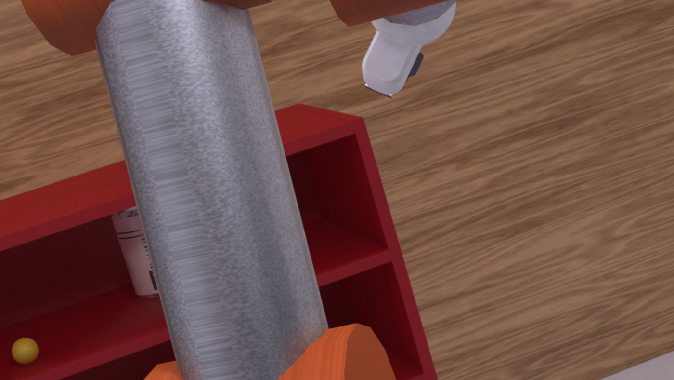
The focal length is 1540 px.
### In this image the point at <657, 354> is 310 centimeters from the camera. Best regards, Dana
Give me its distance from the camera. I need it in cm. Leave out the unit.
310

